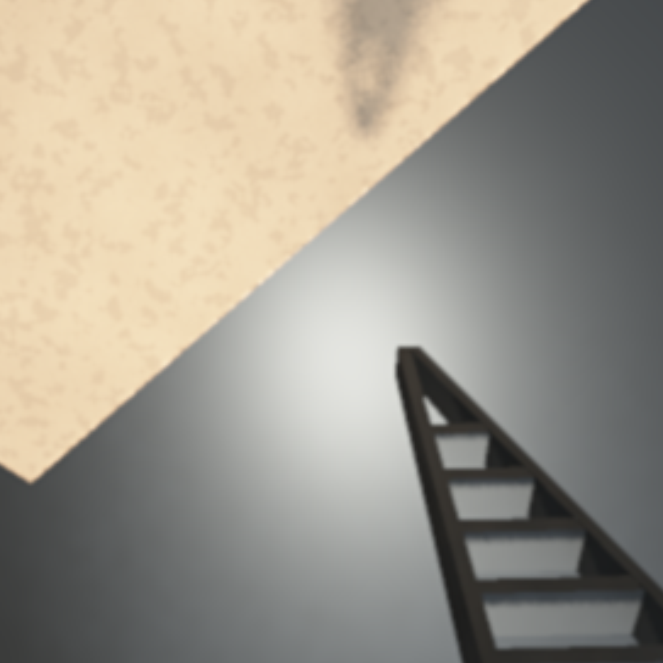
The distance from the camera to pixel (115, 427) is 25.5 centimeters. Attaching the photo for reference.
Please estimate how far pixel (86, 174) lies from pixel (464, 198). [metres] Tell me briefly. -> I get 0.096 m.
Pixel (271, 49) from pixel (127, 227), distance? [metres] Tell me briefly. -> 0.05 m
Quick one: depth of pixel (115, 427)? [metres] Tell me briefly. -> It's 0.255 m, as stated.
